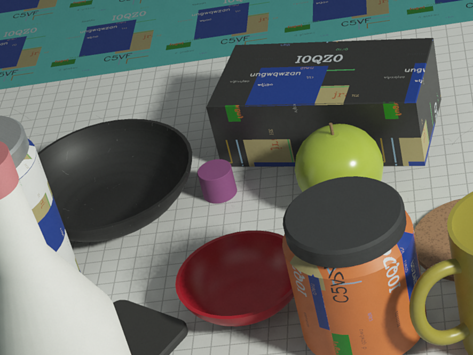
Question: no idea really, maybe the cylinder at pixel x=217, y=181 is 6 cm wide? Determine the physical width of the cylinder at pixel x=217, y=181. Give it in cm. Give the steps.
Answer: Distance from the camera ≈ 106.2 cm
Edges: (200, 185), (234, 177)
Size in the image = √((234 − 200)² + (185 − 177)²) = 35 px
Focal length ≈ 1310 px
Physical size = distance from the camera × size in the image / focal length = 106.2 × 35 / 1310 = 2.8 cm
